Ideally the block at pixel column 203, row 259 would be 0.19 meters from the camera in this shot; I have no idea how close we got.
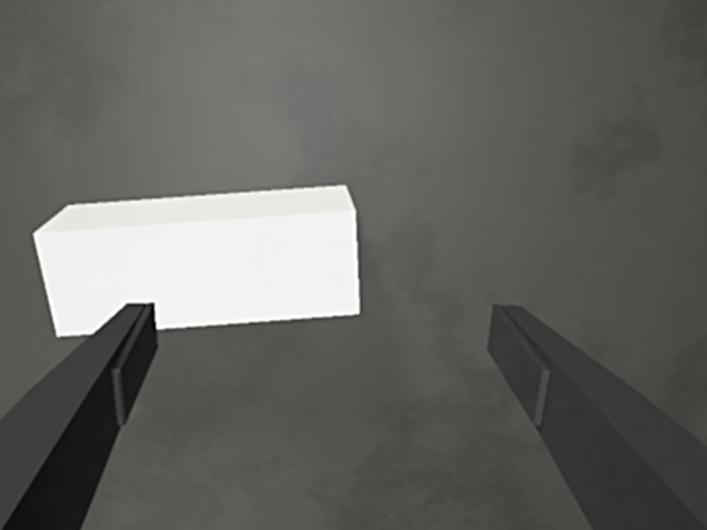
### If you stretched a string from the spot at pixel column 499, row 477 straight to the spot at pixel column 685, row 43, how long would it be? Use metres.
Approx. 0.229 meters

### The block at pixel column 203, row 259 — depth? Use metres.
Approx. 0.241 meters

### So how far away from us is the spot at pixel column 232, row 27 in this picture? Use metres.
Approx. 0.25 meters

